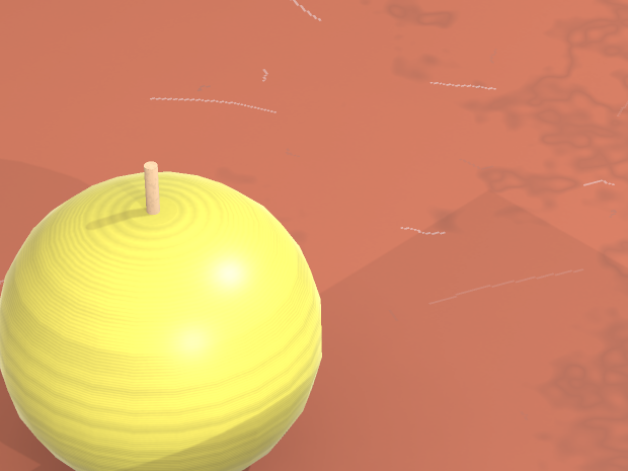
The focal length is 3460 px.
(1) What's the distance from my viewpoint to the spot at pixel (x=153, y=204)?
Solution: 62.8 centimeters
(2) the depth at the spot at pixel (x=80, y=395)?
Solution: 62.2 centimeters
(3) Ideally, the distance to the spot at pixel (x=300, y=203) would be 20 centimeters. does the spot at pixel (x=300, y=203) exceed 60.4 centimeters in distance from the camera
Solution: yes
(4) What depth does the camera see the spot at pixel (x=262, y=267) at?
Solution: 62.8 centimeters
